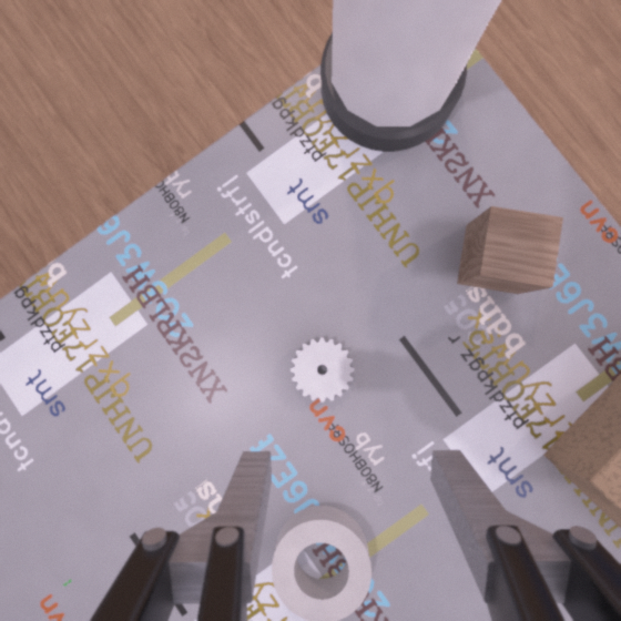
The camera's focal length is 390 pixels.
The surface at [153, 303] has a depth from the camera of 26 cm.
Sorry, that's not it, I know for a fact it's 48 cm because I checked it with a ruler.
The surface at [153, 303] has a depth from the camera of 48 cm.
